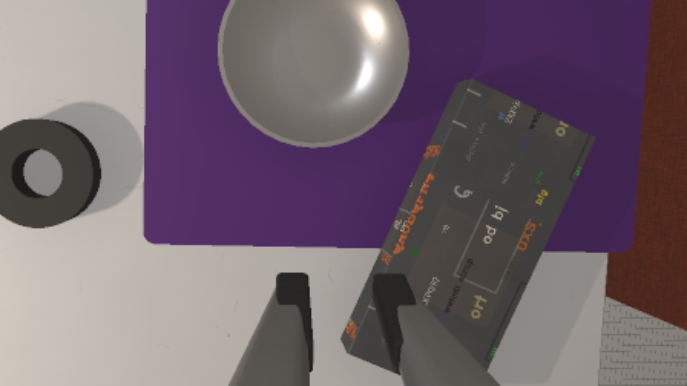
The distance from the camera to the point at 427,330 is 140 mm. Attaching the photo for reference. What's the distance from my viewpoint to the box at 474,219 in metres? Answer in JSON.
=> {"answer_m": 0.454}
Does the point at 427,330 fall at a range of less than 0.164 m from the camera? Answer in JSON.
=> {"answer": true}
